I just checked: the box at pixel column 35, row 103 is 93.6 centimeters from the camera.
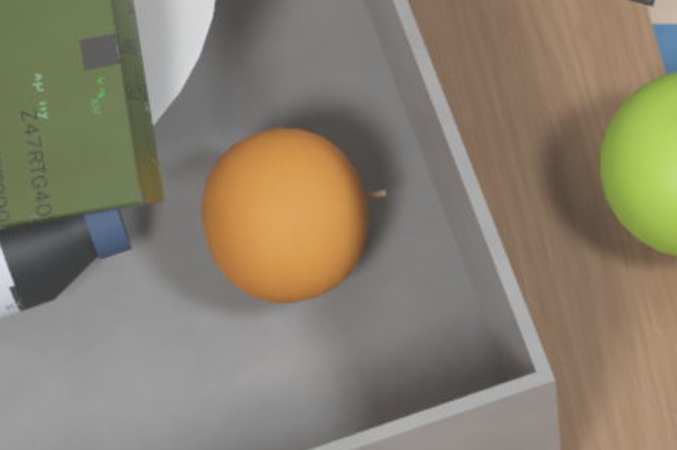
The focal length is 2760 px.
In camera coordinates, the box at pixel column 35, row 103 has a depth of 93.6 centimeters.
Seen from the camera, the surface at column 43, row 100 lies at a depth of 93.5 centimeters.
